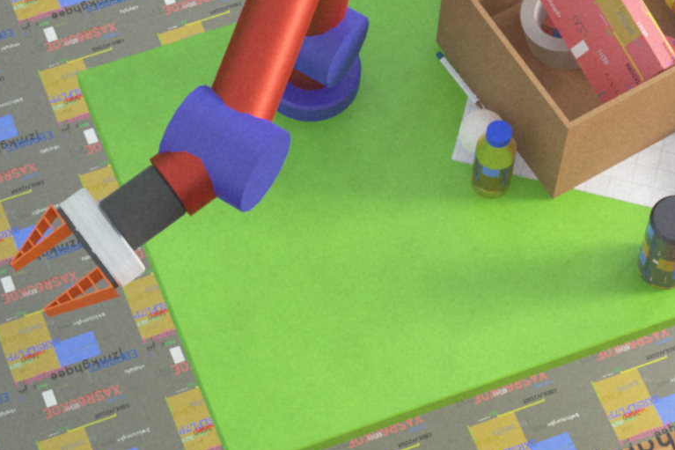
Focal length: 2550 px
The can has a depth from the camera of 2.91 metres.
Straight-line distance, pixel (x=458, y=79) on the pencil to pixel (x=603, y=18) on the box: 0.23 metres.
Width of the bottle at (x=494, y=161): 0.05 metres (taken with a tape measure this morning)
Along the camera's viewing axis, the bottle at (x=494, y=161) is 3.29 metres out.
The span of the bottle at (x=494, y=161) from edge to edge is 0.05 metres.
